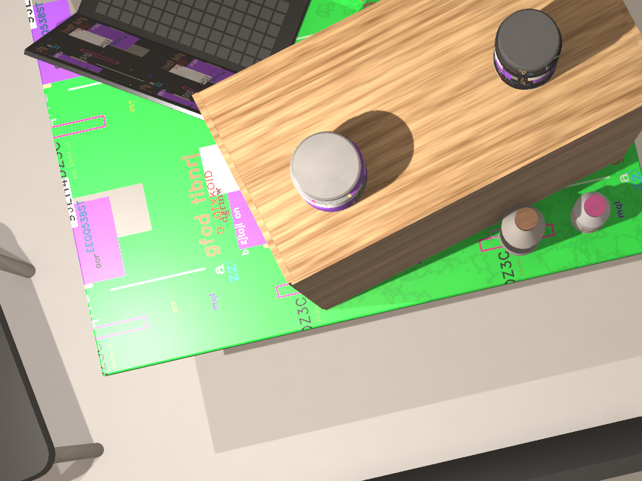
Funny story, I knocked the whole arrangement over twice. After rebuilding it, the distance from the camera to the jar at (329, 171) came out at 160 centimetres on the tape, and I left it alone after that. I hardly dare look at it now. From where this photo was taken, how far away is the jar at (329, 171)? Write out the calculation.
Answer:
Distance from the camera = 160.0 cm, as given
So the depth is 160.0 cm.
